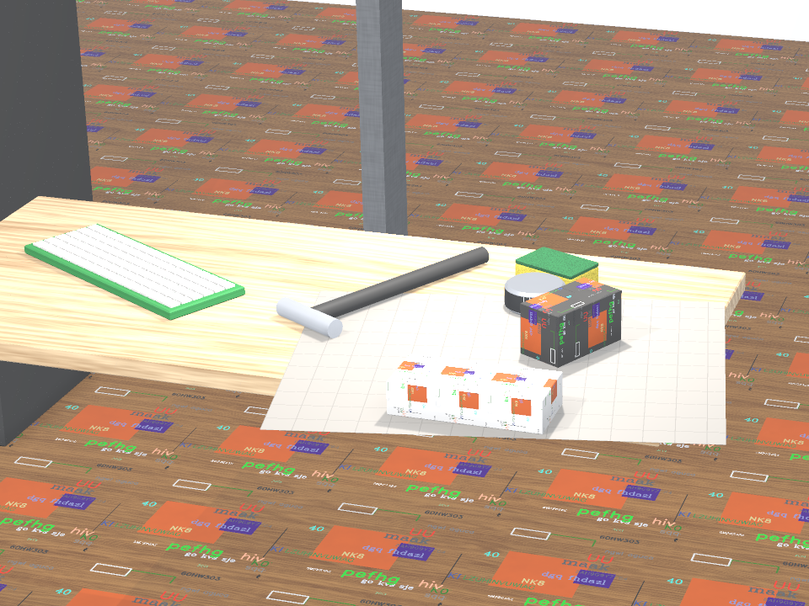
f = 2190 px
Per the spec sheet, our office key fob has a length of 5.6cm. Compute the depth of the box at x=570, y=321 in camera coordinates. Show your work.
Physical size: about 14.8 cm
Endpoints: (520, 343), (621, 301)
Size in the image = sqrt((621 - 520)^2 + (343 - 301)^2) = 109 px
Depth = focal length * physical size / size in the image = 2190 * 14.8 / 109 = 297.4 cm
